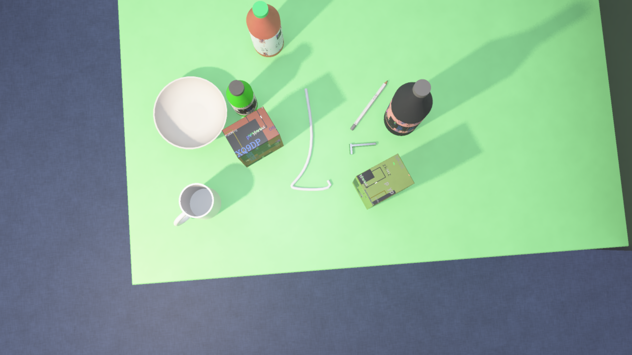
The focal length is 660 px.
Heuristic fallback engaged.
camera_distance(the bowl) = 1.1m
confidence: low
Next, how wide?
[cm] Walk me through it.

Depth: about 142.0 cm
Edges: (153, 112), (226, 112)
Span in the image = 226 - 153 = 73 px
True span = depth * span in the image / focal length = 142.0 * 73 / 660 = 15.7 cm
